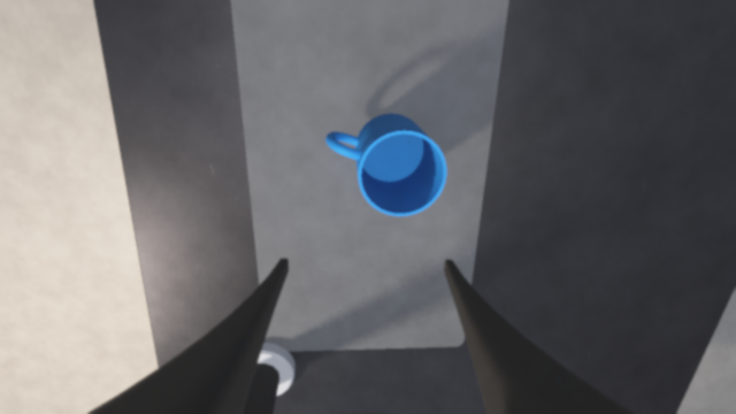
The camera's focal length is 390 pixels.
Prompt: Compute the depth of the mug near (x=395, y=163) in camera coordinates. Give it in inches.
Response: 19

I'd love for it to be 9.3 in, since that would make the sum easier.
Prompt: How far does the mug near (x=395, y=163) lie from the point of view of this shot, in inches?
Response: 19

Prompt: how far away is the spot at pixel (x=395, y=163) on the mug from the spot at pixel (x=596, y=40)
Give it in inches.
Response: 10.5

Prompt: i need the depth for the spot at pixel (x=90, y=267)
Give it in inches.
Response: 49.4

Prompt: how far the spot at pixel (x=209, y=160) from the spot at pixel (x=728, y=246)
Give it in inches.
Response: 28.3

